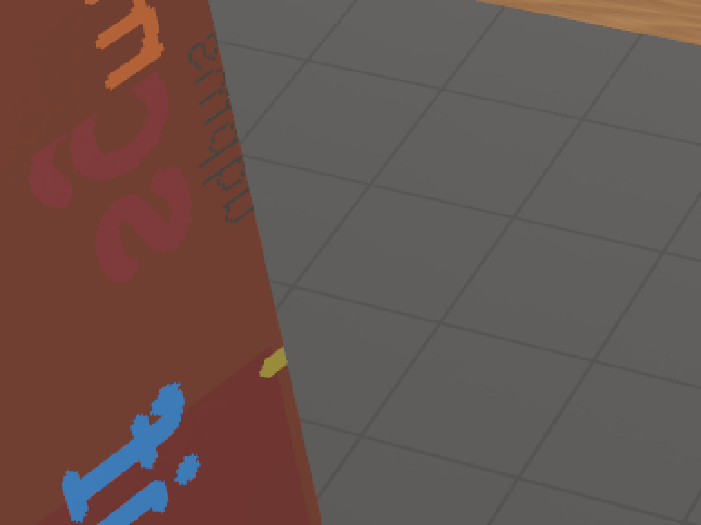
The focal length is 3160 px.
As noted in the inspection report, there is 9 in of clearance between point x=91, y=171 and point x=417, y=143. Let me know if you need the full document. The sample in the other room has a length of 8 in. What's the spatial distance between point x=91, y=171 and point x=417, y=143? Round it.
9 in

